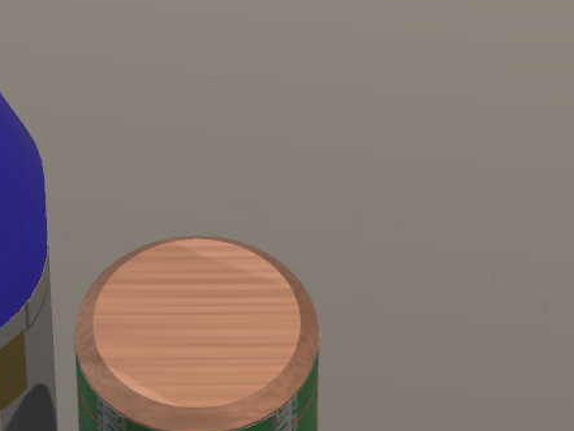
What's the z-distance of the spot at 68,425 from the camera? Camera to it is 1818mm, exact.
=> 1818mm
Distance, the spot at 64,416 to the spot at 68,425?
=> about 6mm
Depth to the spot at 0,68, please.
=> about 1661mm
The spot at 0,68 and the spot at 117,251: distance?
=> about 99mm
